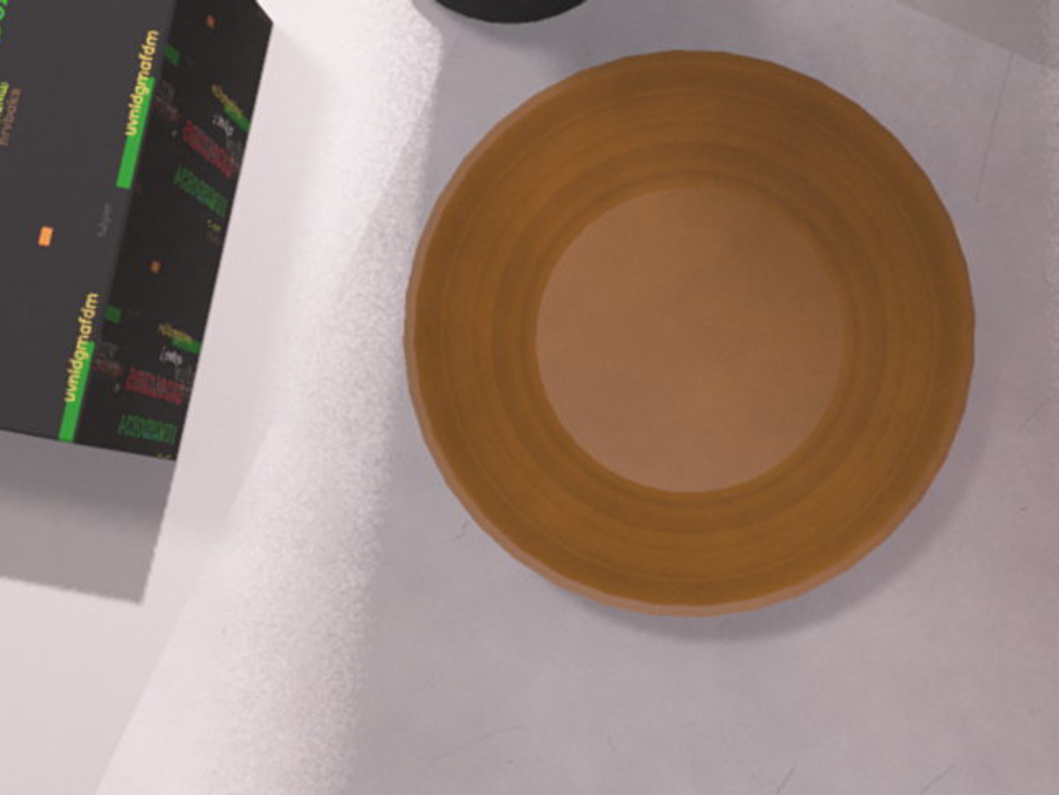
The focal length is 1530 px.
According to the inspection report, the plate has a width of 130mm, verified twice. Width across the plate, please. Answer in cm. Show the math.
Real span ≈ 13.0 cm, as given
So the width is 13.0 cm.
